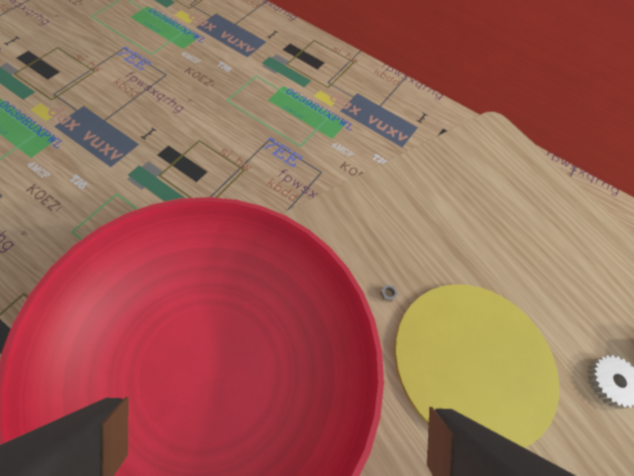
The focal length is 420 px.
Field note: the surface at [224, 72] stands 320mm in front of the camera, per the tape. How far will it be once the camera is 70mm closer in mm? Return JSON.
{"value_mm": 250}
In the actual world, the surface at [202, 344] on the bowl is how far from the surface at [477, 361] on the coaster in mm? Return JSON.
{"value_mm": 149}
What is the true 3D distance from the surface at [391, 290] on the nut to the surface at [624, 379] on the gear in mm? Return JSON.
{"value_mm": 132}
